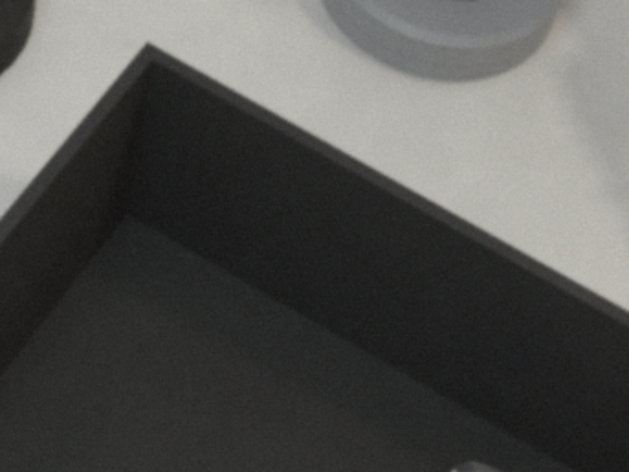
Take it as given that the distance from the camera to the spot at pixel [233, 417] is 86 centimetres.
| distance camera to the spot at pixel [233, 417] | 86 centimetres |
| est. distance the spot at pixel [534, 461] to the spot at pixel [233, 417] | 13.6 centimetres |
